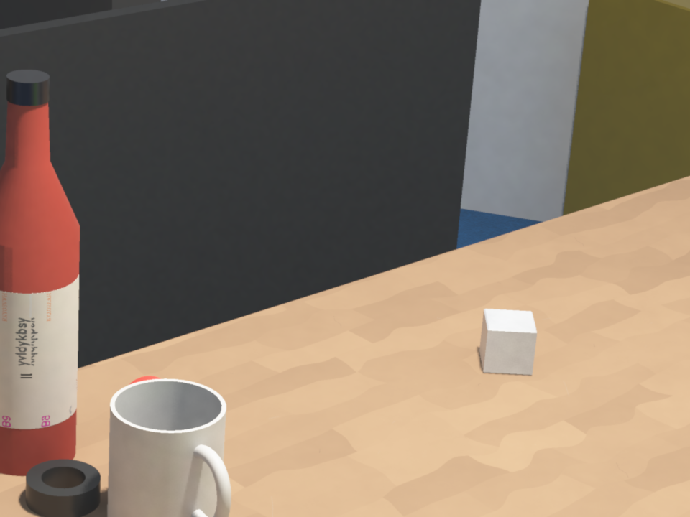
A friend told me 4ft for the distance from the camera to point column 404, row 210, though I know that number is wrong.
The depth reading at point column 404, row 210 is 8ft.
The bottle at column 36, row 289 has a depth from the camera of 5ft.
